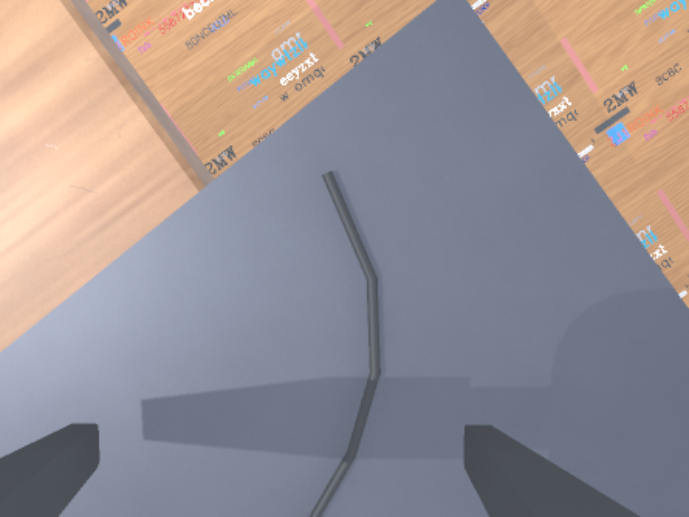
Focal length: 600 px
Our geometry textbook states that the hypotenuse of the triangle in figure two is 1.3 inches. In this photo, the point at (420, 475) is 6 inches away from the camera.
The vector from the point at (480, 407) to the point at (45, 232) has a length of 5 inches.
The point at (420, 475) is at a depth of 6 inches.
